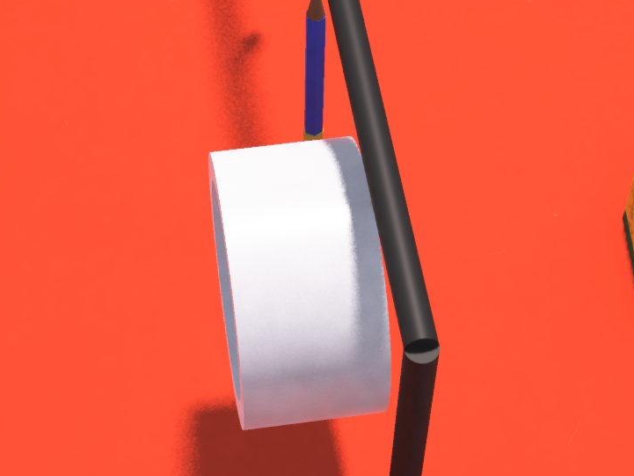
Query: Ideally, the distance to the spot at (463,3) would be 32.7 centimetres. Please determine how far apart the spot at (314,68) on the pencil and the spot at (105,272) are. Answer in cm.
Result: around 13.3 centimetres
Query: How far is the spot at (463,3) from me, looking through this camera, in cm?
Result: around 80.9 centimetres
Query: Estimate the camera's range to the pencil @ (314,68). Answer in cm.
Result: around 66.1 centimetres
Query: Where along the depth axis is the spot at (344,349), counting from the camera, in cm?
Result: around 55.1 centimetres
